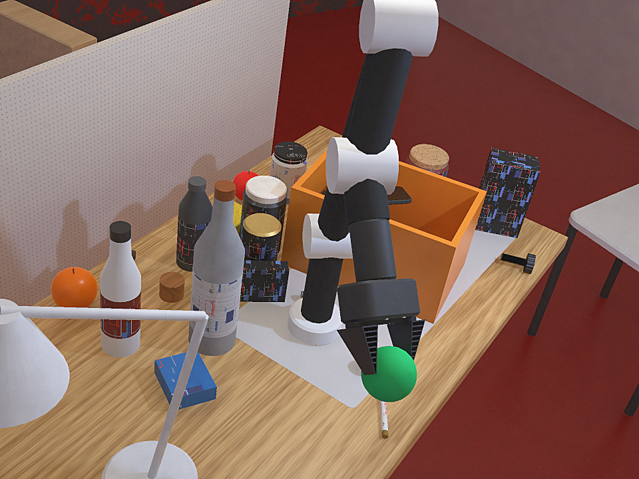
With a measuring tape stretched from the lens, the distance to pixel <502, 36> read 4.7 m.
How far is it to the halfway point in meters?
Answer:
2.35 m
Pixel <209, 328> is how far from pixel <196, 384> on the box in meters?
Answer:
Roughly 0.1 m
